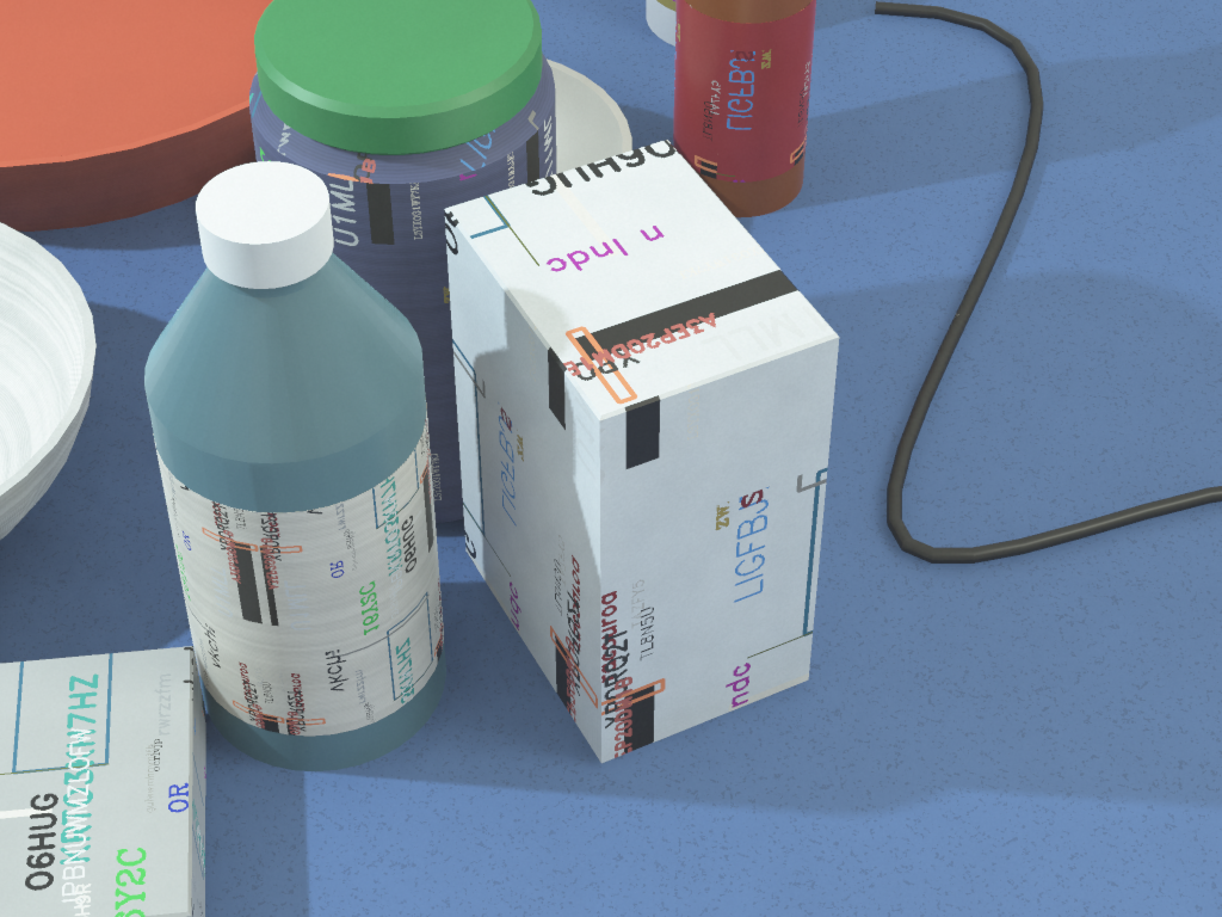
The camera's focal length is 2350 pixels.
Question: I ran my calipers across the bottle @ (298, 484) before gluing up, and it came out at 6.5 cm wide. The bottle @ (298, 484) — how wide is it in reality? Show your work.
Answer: True size: about 6.5 cm (your figure)
So the width is 6.5 cm.
